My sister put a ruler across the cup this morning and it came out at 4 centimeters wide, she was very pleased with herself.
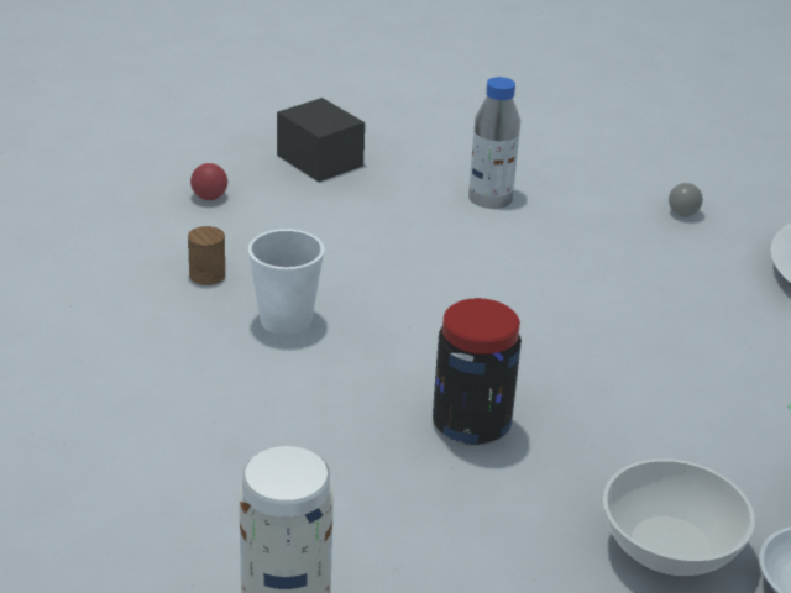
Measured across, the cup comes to 4 centimeters.
